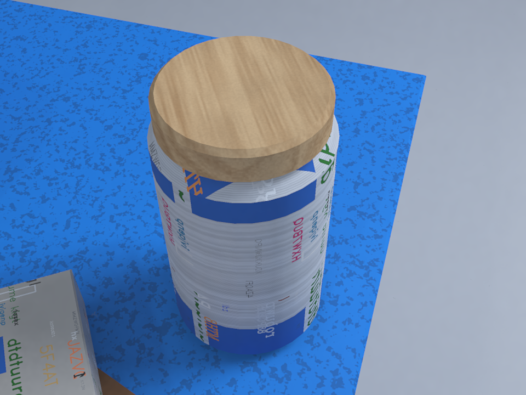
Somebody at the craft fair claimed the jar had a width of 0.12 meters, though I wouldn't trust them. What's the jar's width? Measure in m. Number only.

0.064

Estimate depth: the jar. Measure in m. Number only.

0.214

